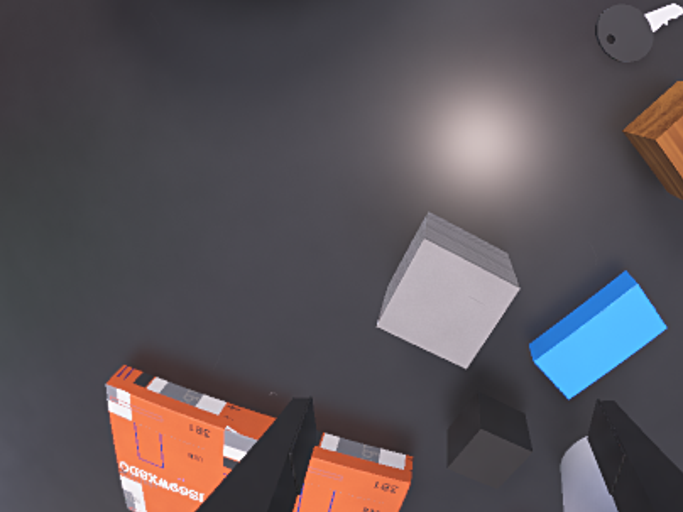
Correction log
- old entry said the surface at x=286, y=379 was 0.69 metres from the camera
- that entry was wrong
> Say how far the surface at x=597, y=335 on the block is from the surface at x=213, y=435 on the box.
around 0.21 metres
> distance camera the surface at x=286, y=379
around 0.25 metres
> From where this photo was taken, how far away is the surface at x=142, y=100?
around 0.22 metres
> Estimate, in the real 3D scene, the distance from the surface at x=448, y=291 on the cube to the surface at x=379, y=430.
around 0.12 metres
